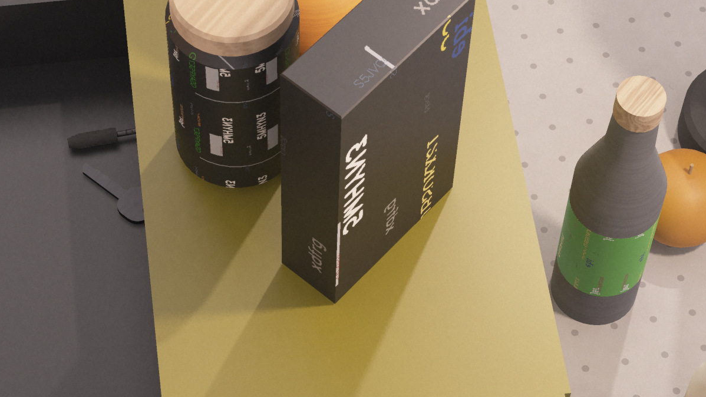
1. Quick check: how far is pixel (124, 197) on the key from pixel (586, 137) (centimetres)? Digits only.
42.2
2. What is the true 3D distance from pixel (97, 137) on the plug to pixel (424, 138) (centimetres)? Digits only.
27
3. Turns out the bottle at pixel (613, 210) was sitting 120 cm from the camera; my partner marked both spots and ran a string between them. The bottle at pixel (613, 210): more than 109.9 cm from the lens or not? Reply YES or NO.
YES
